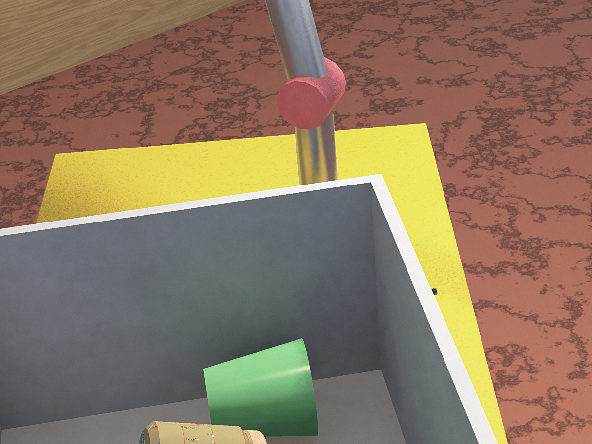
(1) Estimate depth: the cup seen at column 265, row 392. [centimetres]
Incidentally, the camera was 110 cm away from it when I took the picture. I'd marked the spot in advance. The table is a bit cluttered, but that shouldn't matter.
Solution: 110 cm
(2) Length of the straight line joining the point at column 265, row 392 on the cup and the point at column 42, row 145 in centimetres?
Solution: 227.7 cm
